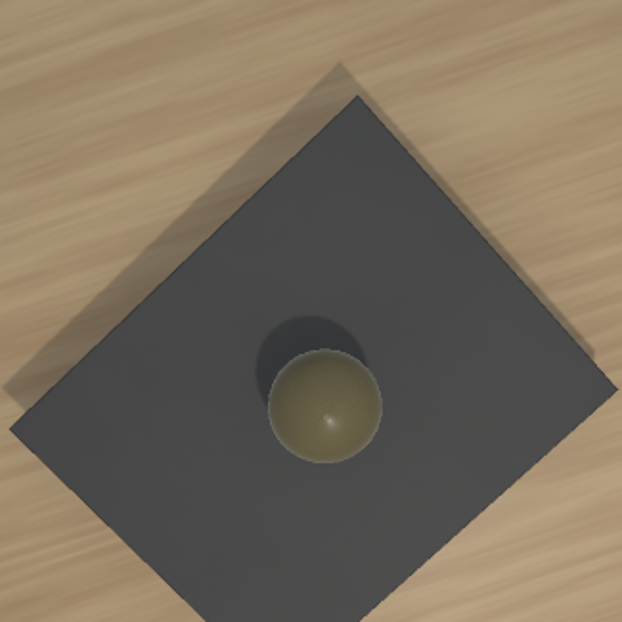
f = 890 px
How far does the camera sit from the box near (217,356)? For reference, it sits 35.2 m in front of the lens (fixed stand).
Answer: Roughly 35.2 cm. The 35.2 m figure must have the wrong number or unit.
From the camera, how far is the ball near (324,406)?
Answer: 31.1 cm.
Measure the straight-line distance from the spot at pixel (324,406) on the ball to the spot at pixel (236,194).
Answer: 11.4 cm.
